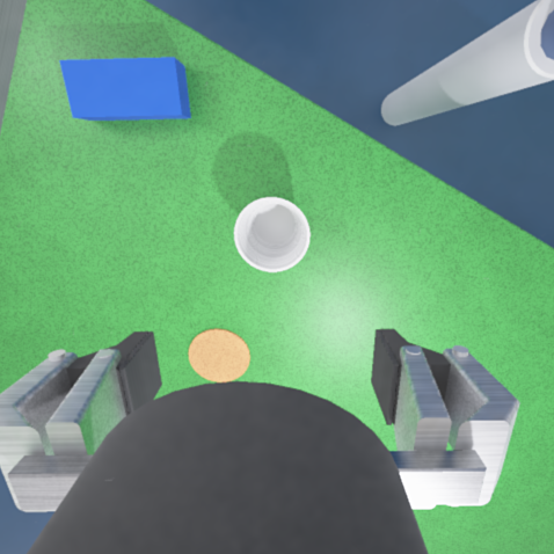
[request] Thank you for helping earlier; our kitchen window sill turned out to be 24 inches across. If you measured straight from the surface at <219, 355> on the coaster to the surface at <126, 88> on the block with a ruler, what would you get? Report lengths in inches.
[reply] 15
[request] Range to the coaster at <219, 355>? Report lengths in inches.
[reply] 21.2
